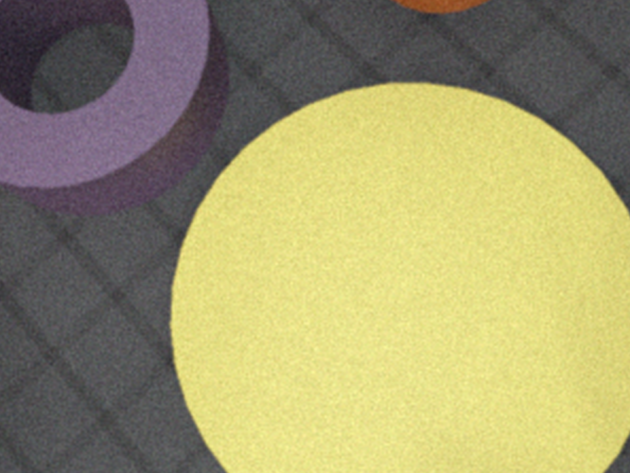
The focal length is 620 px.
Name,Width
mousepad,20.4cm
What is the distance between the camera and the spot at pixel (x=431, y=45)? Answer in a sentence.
That's 14.5cm.
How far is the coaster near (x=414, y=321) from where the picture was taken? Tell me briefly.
12.5cm from the camera.
